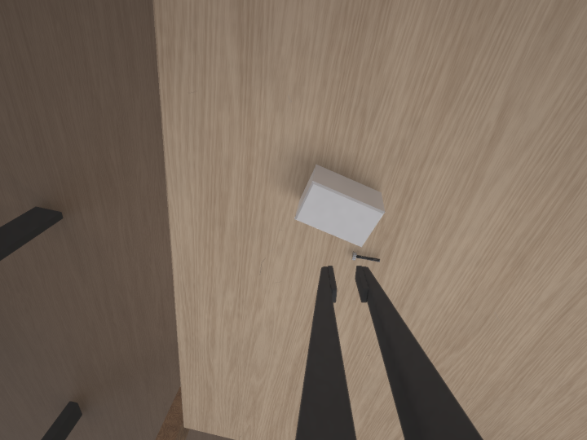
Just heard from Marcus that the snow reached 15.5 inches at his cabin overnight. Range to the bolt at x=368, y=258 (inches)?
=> Roughly 10.4 inches from the viewpoint.
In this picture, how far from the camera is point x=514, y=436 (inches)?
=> Maybe 14.6 inches.
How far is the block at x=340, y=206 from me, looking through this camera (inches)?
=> The block at x=340, y=206 sits about 8.3 inches away.
